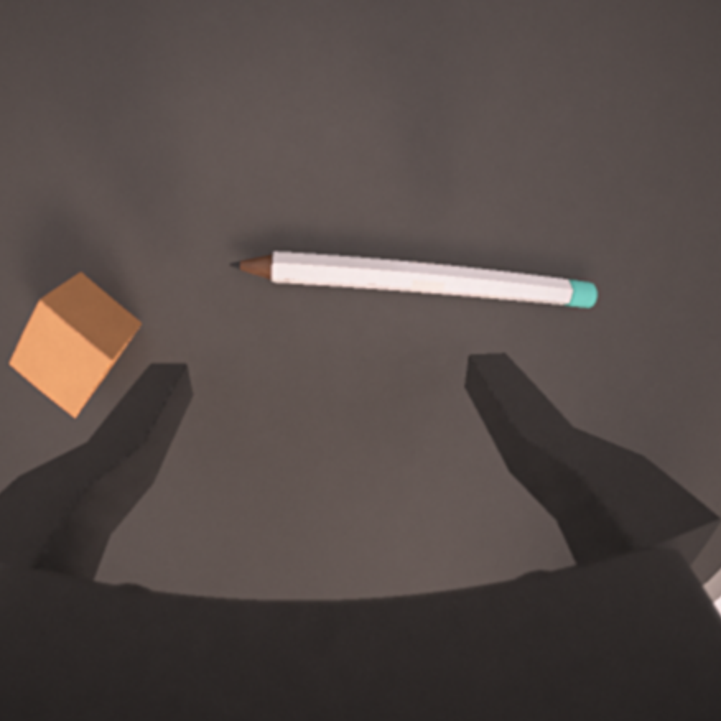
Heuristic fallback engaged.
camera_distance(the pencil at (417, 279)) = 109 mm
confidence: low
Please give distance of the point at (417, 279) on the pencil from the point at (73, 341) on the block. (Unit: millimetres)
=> 94
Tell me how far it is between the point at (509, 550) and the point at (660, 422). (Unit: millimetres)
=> 99
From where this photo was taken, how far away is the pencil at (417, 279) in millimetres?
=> 117
